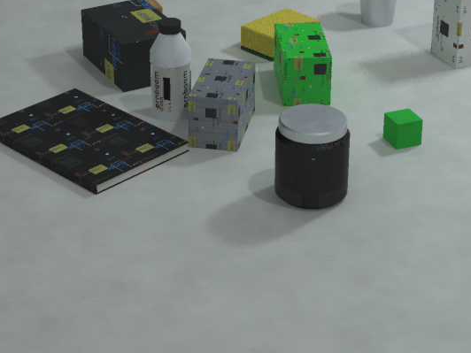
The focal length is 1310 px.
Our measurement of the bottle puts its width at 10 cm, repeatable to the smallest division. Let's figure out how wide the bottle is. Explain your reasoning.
True size = 10.0 cm, as given
Answer: 10.0 cm
